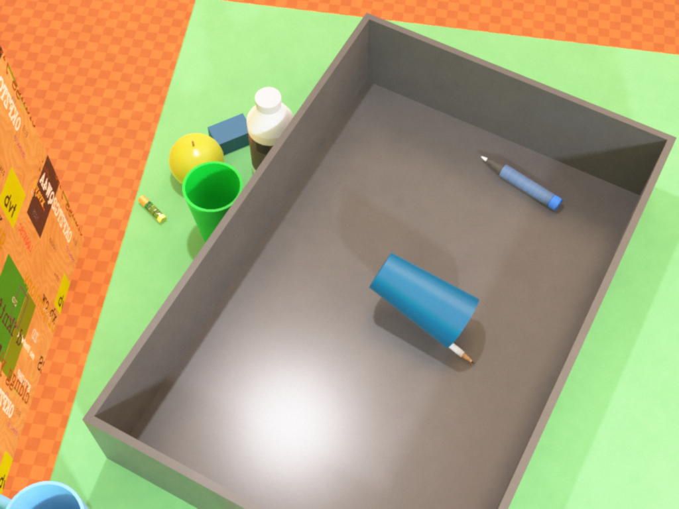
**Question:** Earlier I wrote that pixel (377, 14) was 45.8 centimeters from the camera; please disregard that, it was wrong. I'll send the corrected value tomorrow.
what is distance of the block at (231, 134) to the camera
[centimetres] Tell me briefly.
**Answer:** Around 125 cm.

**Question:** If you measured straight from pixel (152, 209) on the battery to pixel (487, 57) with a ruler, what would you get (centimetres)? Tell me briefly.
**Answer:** About 49.8 cm apart.

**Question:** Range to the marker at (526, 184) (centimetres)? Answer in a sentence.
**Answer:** The depth is 122.4 cm.

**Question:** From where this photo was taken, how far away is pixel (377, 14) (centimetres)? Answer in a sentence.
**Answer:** It's about 243.2 cm away.

